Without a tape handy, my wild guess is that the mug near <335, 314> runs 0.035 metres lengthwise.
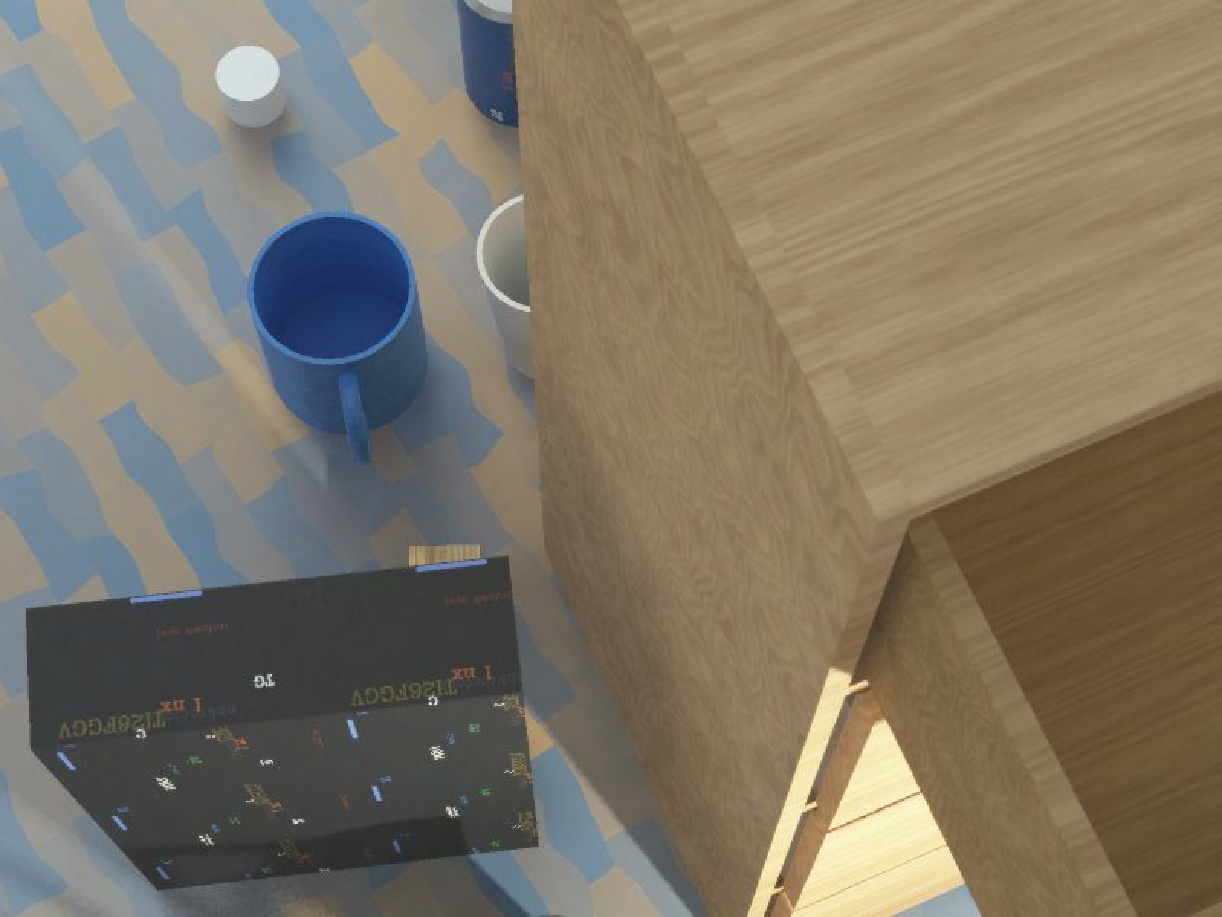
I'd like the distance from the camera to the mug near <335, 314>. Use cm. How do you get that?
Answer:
True span ≈ 12.5 cm
Endpoints: (308, 215), (375, 428)
Span in pixels = √((375 - 308)² + (428 - 215)²) = 223 px
Focal length ≈ 2400 px
Depth = focal length · true span / span in pixels = 2400 · 12.5 / 223 = 134.5 cm
